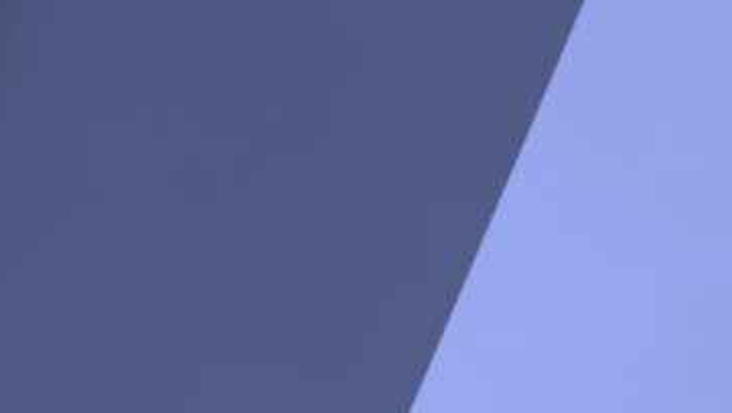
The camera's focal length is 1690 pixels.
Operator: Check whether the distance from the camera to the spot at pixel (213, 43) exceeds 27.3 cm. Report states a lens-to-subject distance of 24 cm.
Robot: no
